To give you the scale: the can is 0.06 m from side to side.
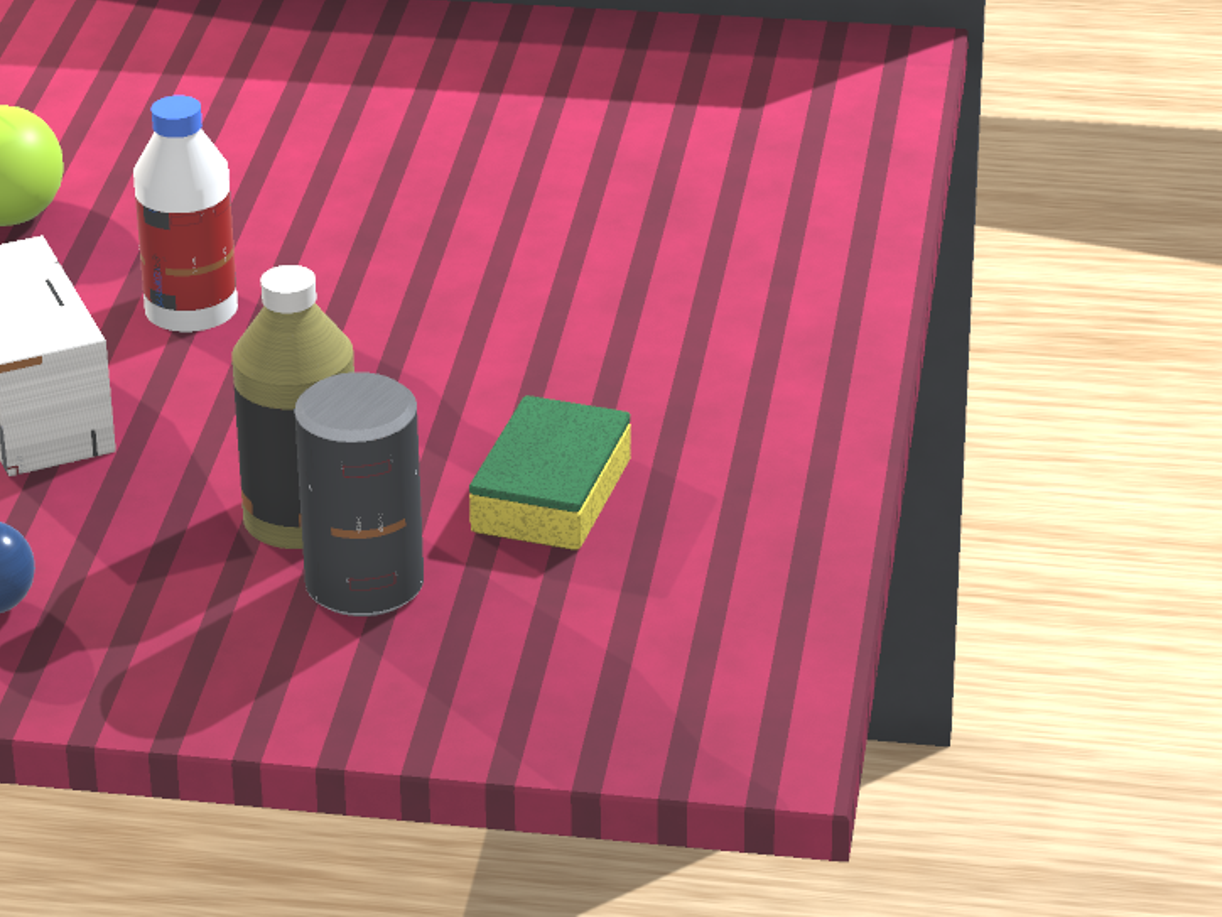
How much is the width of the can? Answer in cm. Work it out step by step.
Actual size ≈ 6.0 cm (as stated)
So the width is 6.0 cm.
